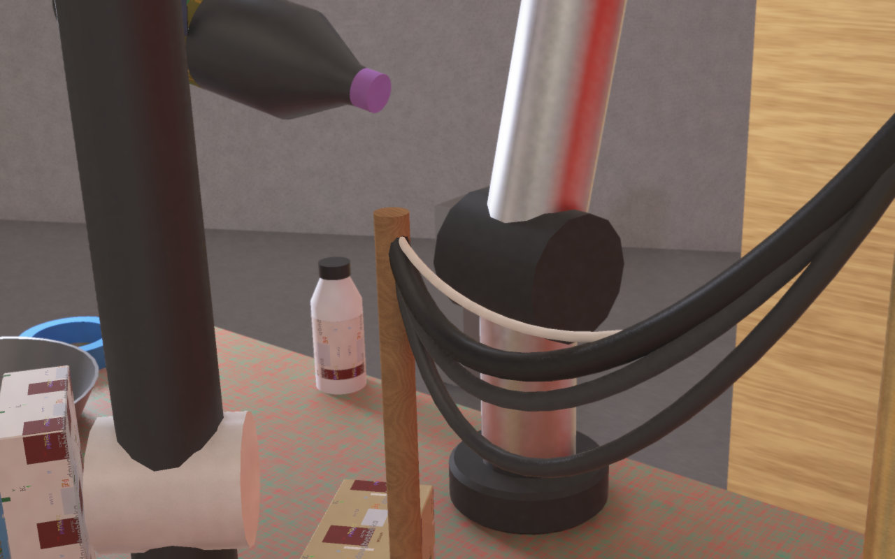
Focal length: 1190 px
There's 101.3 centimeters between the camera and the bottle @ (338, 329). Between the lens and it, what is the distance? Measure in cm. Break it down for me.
Depth ≈ 101.3 cm (from the question)
No estimate is needed, so the answer is 101.3 cm.
